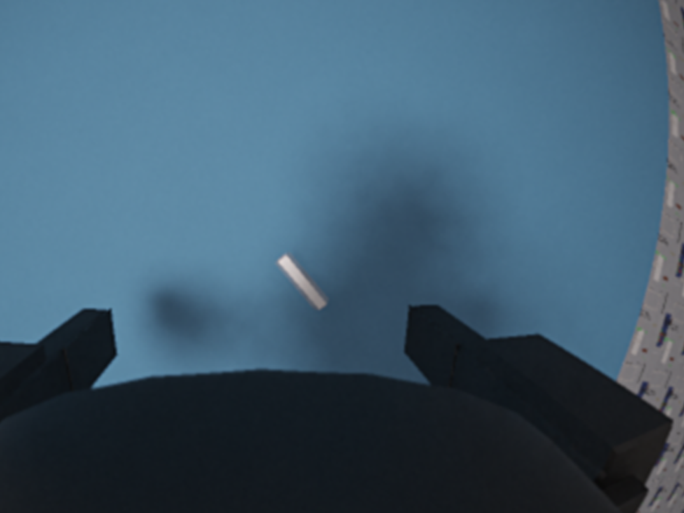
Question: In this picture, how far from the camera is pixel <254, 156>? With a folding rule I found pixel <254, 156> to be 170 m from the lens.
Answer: That 170 m doesn't fit this picture. I'd estimate 172 mm.

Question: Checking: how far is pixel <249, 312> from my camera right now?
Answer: 180 mm.

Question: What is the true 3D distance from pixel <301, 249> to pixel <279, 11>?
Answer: 120 mm.

